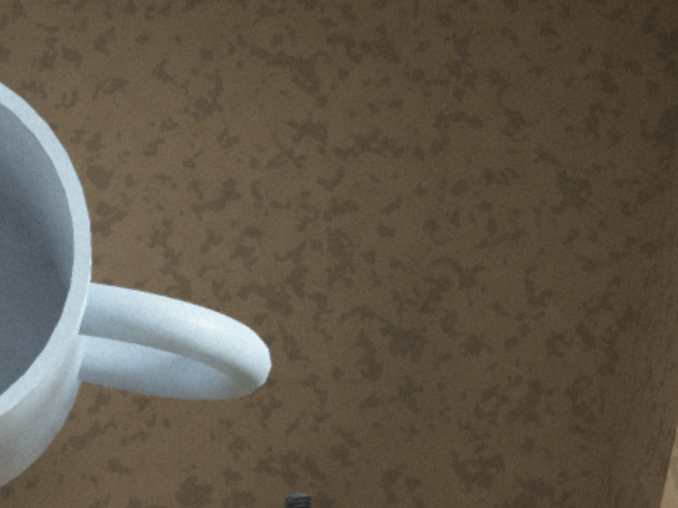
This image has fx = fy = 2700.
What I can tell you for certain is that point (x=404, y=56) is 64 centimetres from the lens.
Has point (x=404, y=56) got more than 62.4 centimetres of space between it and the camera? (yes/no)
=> Yes
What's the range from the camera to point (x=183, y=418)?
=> The camera is 61.7 centimetres from point (x=183, y=418).
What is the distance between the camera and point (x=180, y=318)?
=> The depth is 53.5 centimetres.
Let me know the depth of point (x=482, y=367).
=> That's 62.6 centimetres.
